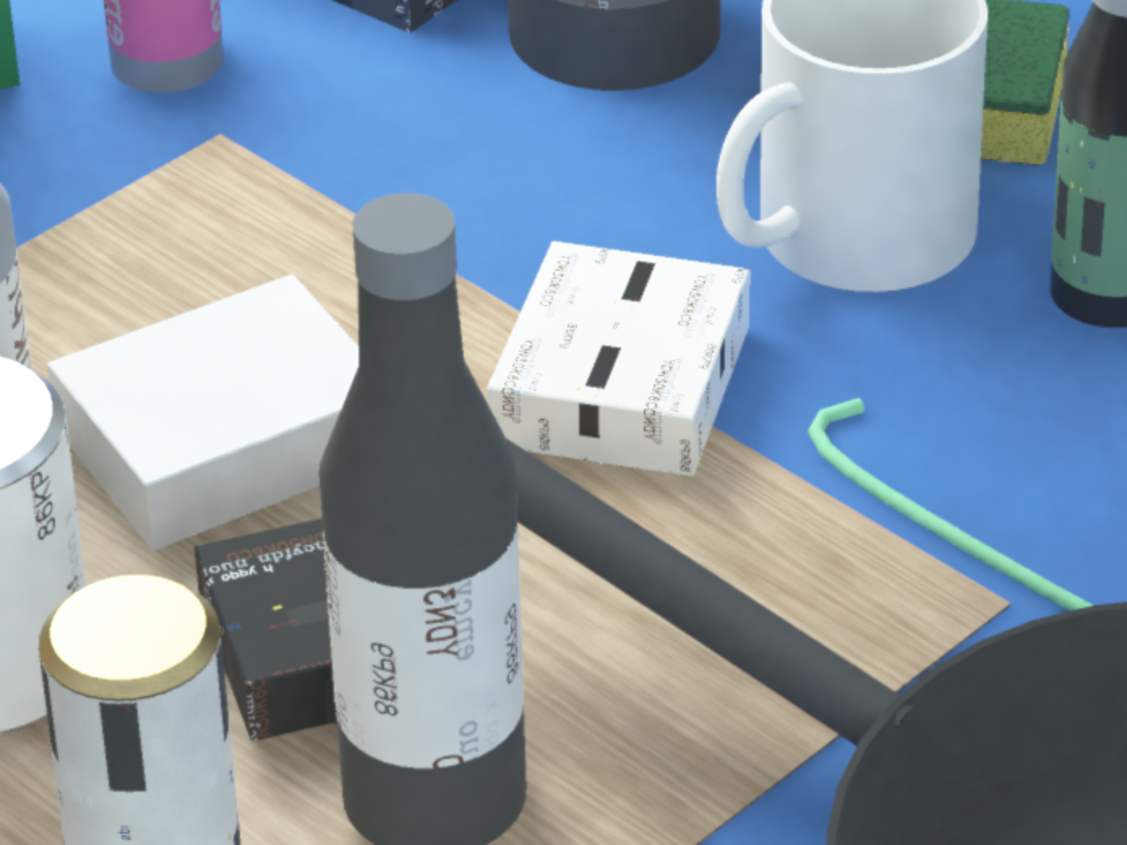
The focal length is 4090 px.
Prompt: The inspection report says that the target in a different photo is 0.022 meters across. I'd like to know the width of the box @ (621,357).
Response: Approximately 0.08 meters.

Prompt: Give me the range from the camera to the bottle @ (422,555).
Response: 1.24 meters from the camera.

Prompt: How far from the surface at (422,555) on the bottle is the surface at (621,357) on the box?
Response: That's roughly 0.25 meters.

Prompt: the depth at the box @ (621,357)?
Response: Close to 1.47 meters.

